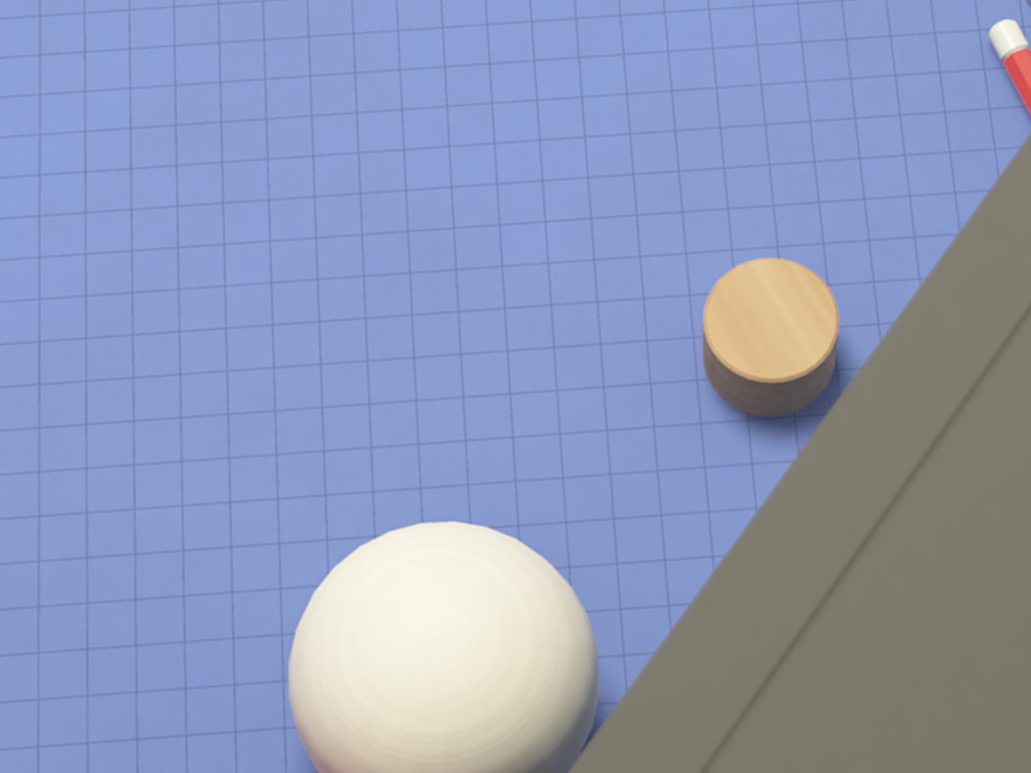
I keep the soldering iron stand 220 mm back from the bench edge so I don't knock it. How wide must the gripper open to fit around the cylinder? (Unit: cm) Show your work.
Depth ≈ 69.7 cm
Edge pixels: (704, 335), (837, 339)
Size in the image = √((837 - 704)² + (339 - 335)²) = 133 px
Focal length ≈ 3040 px
Real size = depth × size in the image / focal length = 69.7 × 133 / 3040 = 3.0 cm
